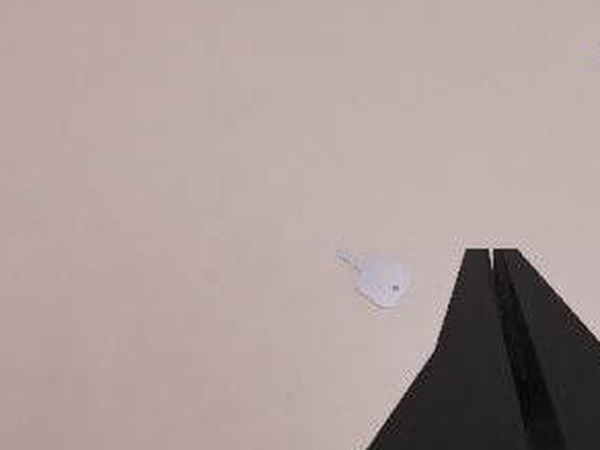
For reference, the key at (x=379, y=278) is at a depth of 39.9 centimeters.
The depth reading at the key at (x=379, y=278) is 39.9 centimeters.
